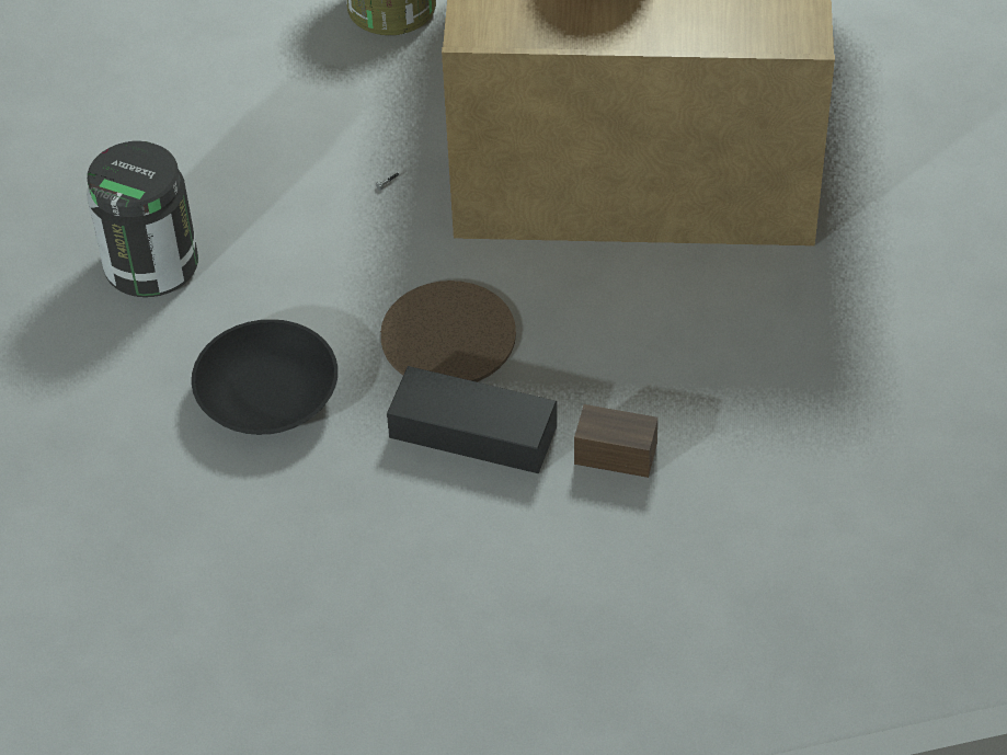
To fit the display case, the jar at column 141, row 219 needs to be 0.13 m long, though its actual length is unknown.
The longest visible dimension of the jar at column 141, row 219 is 0.12 m.
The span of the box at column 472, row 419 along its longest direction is 0.12 m.
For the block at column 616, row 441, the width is 0.06 m.
